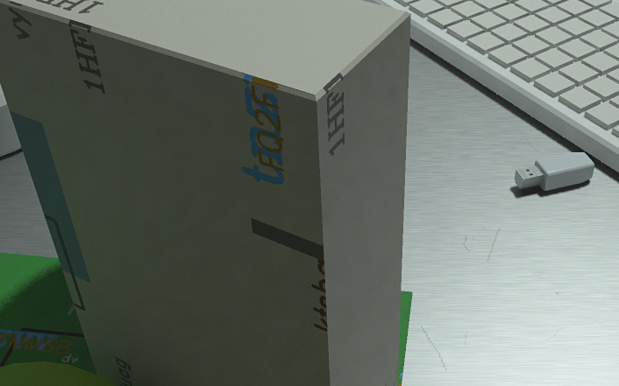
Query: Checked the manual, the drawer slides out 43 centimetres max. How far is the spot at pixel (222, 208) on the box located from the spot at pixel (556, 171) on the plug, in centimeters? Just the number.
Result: 25.5
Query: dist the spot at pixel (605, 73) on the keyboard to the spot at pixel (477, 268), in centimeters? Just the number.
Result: 16.8
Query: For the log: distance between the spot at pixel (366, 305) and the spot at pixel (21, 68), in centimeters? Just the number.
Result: 10.4
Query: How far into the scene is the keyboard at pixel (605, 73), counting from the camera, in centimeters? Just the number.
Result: 46.3
